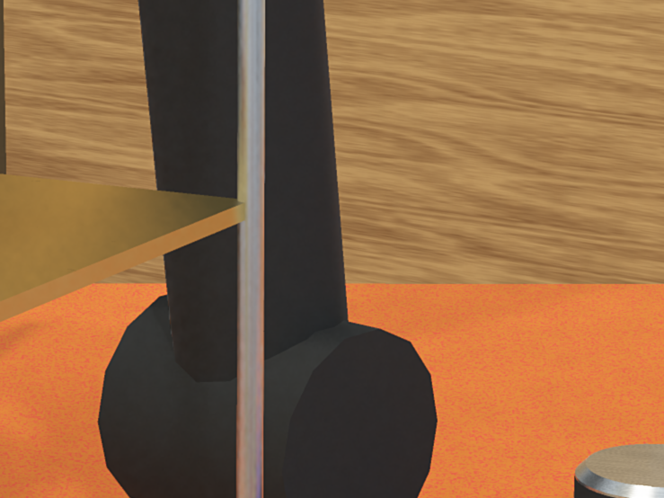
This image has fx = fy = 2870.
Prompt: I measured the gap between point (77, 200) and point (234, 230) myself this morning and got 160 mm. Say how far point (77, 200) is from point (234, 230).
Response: 160 mm

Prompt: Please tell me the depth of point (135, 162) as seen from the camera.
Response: 4269 mm

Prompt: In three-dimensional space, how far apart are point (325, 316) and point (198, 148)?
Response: 91 mm

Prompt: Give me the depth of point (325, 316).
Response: 1175 mm

